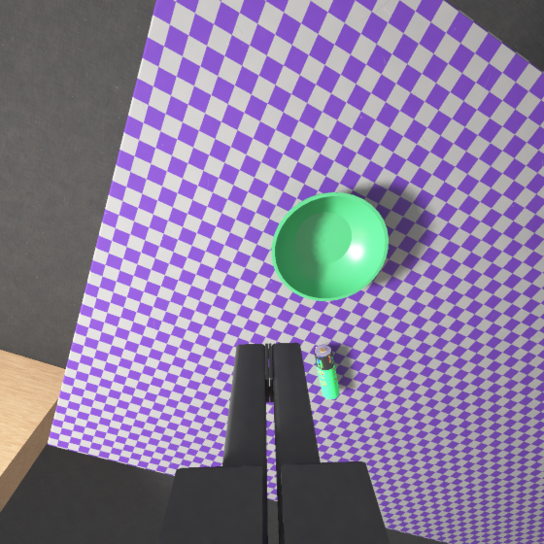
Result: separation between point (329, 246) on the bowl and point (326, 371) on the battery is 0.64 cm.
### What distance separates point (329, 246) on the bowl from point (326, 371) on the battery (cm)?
That 0.64 cm doesn't fit this picture. I'd estimate 15 cm.

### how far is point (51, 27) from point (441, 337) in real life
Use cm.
Roughly 111 cm in a straight line.

